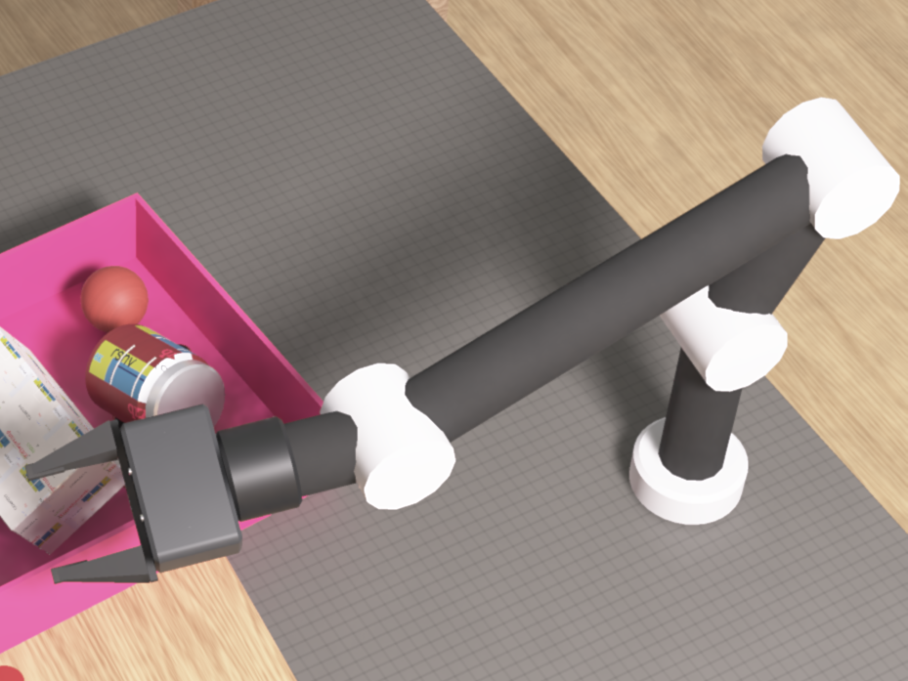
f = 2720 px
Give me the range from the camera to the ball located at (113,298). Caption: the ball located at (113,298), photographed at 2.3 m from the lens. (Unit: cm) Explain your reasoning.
Depth = 230.0 cm (your figure)
No estimate is needed, so the answer is 230.0 cm.
